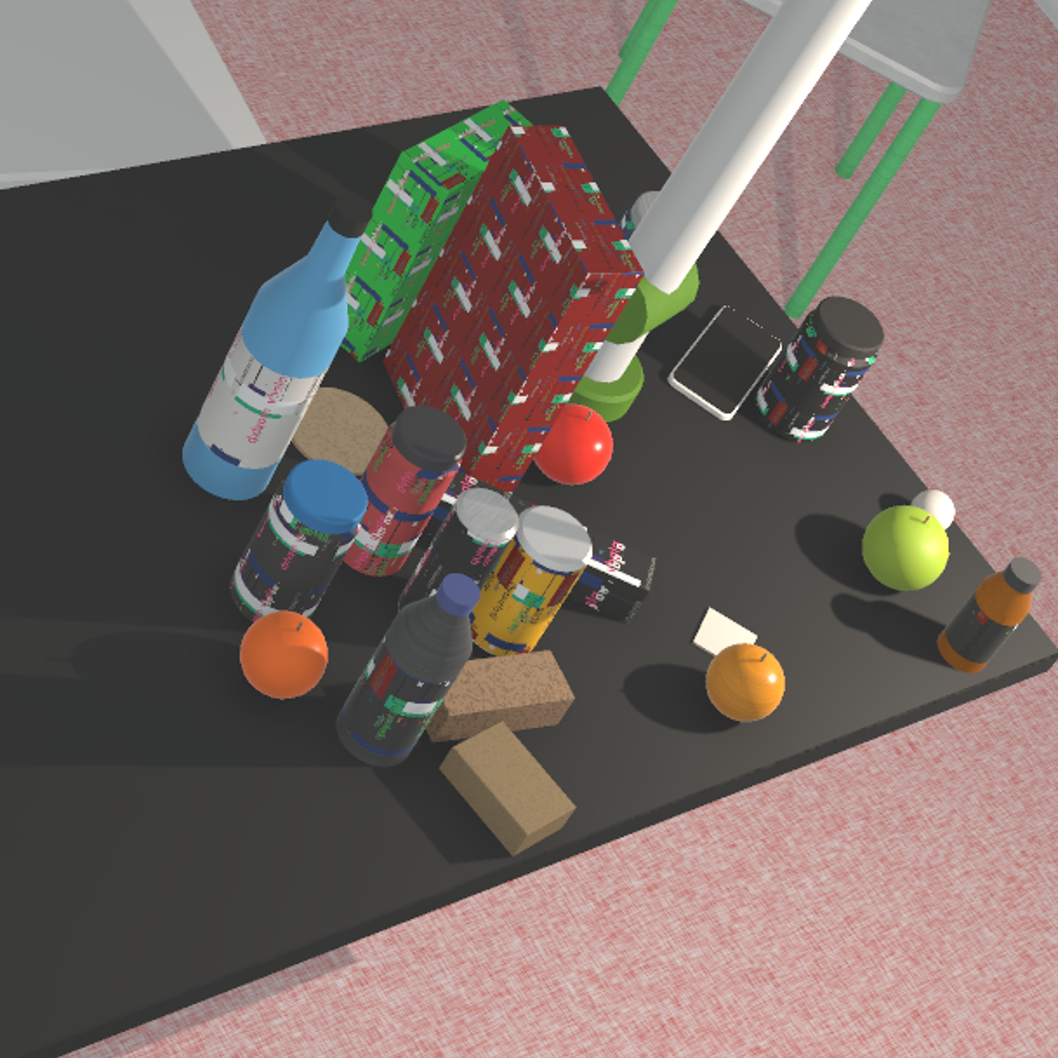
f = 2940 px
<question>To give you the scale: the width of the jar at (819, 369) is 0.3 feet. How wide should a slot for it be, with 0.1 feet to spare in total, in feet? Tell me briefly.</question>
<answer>That would be 0.4 feet.</answer>
